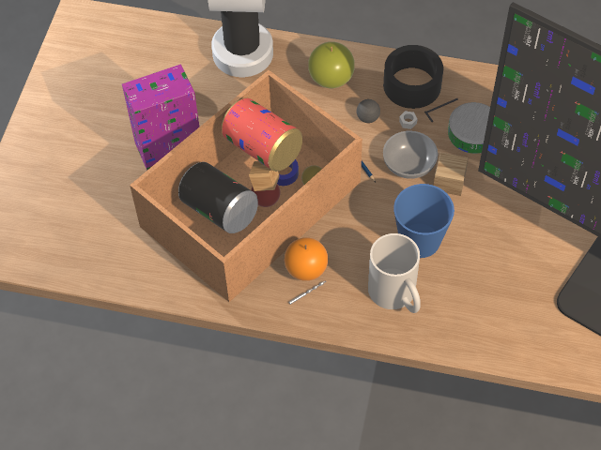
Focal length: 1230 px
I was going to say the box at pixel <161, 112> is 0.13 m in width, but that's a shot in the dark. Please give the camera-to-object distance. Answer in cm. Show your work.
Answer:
Real span ≈ 10.5 cm
Edge pixels: (131, 127), (196, 106)
Span in the image = √((196 - 131)² + (127 - 106)²) = 68 px
Depth = focal length · real span / span in the image = 1230 · 10.5 / 68 = 189.9 cm
